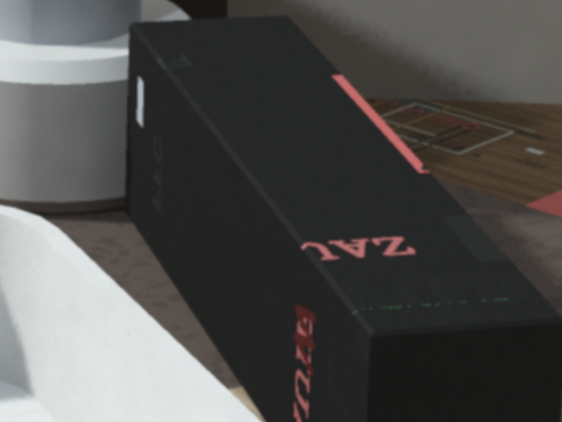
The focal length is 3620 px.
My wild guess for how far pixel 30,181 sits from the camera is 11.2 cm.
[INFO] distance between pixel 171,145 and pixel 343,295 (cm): 12.2
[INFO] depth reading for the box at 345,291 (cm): 63.6
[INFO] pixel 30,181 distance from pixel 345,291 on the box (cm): 16.7
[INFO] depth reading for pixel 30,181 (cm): 78.8
